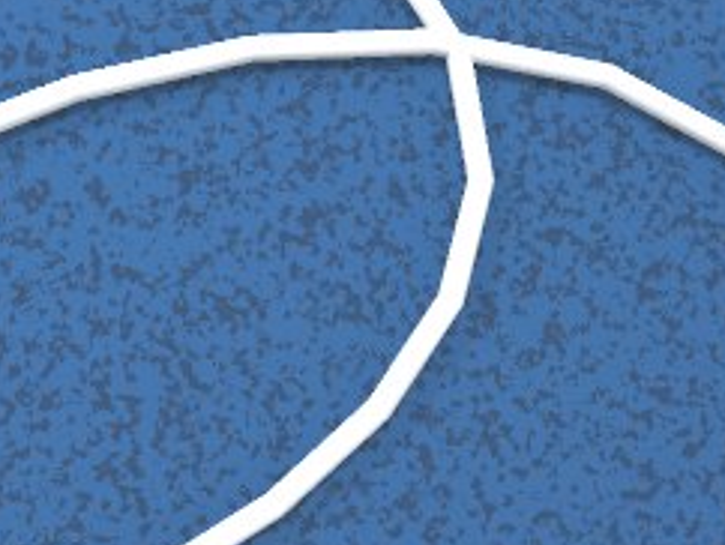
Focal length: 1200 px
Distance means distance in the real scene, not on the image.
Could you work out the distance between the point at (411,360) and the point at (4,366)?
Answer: ~5.6 cm.
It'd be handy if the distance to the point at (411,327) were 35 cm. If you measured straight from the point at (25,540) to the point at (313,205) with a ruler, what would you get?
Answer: ~6 cm.
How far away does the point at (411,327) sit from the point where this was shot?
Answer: ~17.3 cm.
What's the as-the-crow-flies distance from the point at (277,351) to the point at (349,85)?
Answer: ~3.9 cm.
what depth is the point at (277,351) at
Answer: ~16.9 cm.
